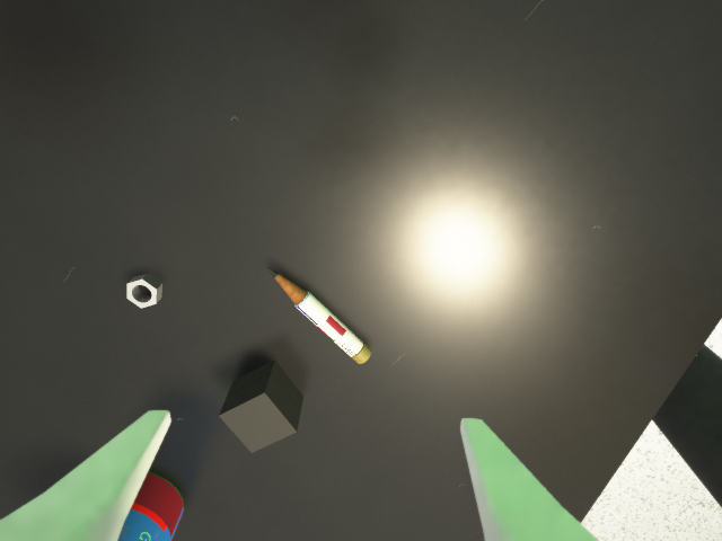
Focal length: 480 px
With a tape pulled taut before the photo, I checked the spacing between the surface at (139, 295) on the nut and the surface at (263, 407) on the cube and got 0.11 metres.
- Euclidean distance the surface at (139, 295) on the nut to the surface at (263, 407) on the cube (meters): 0.11
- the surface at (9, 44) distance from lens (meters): 0.26
